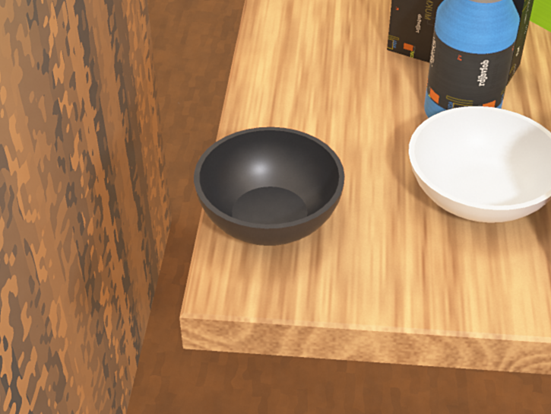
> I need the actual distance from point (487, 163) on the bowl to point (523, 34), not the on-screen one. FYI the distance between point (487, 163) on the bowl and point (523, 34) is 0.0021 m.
About 0.105 m, going by the photo. Is 0.0021 m a typo?
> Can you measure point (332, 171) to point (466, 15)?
0.119 m.
